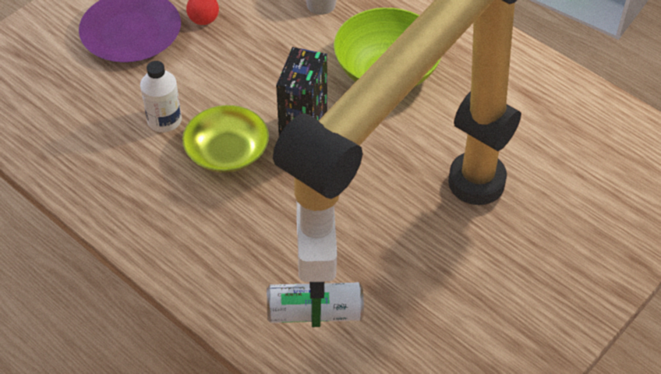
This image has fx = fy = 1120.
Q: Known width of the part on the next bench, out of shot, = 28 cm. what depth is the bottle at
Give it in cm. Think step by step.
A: Physical size ≈ 6.0 cm
Edge pixels: (142, 99), (177, 93)
Size in the image = √((177 - 142)² + (99 - 93)²) = 36 px
Depth = focal length · physical size / size in the image = 1120 · 6.0 / 36 = 186.7 cm
